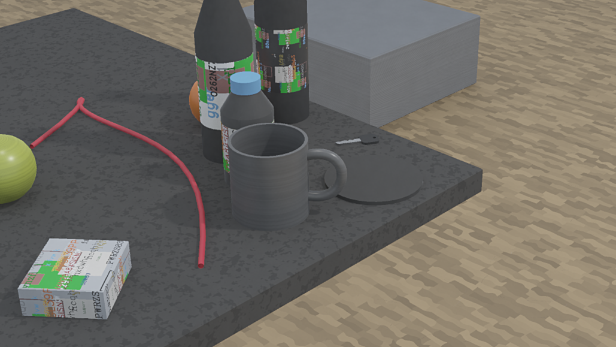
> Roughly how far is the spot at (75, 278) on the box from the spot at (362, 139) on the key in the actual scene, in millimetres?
Approximately 392mm
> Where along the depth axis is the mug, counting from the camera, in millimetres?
Approximately 873mm
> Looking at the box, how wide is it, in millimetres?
Approximately 81mm
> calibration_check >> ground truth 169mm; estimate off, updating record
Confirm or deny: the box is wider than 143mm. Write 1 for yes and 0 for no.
1
